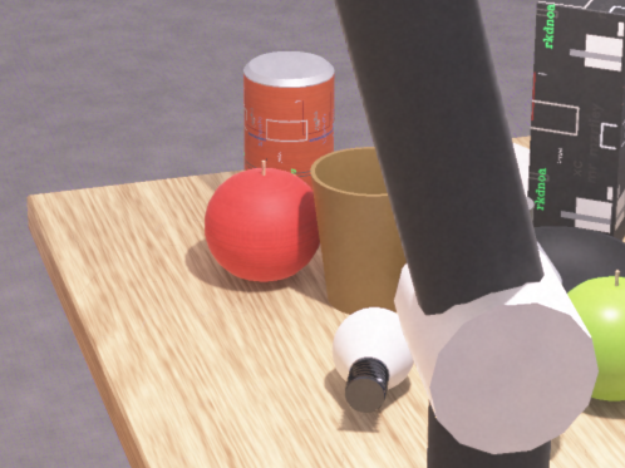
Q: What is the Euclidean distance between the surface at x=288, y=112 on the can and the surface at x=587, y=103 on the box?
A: approximately 0.22m
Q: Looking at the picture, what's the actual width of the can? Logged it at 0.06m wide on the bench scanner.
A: 0.06m
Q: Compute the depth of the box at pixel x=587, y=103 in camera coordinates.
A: approximately 1.36m
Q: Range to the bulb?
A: approximately 1.18m
